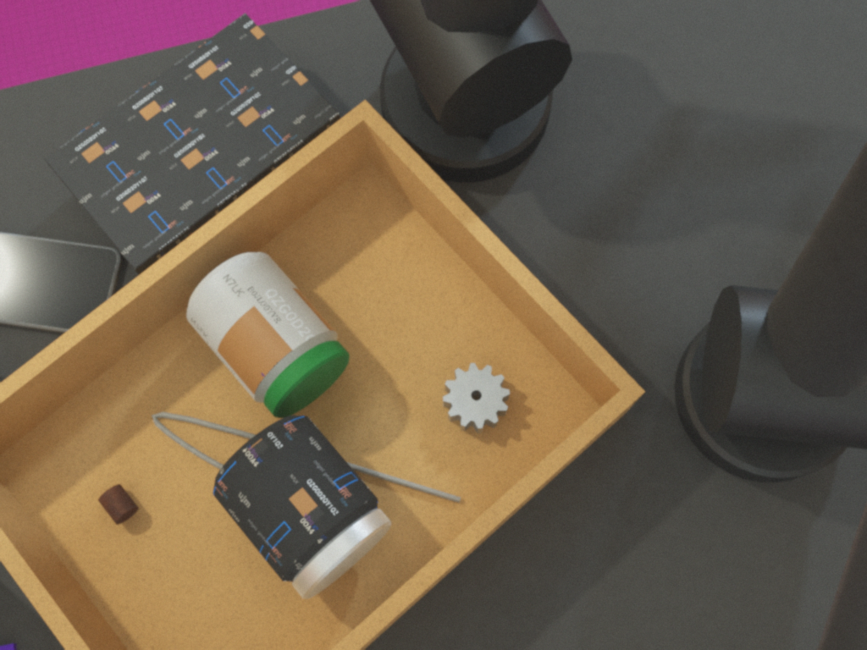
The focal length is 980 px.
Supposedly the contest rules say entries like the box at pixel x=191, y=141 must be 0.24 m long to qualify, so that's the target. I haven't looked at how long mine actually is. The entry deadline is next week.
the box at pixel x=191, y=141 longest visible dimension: 0.19 m
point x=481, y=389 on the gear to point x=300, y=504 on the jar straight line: 0.17 m
